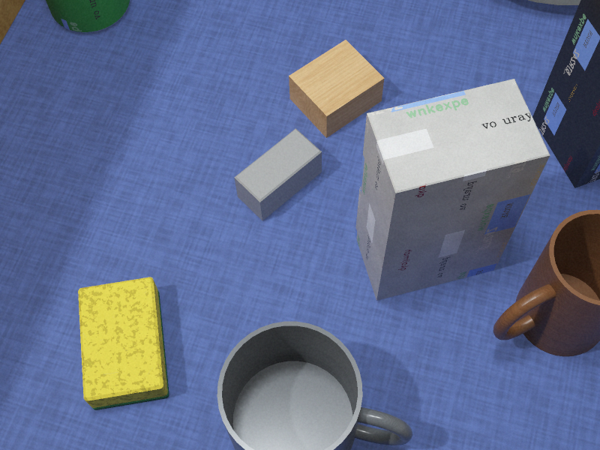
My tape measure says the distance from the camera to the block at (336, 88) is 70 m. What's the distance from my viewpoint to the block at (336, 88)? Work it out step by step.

70 m can't be right, so I'll go by the picture.
True size ≈ 6.9 cm
Edges: (302, 110), (370, 64)
Size in pixels = √((370 - 302)² + (110 - 64)²) = 82 px
Focal length ≈ 840 px
Depth = focal length × true size / size in pixels = 840 × 6.9 / 82 = 70.7 cm
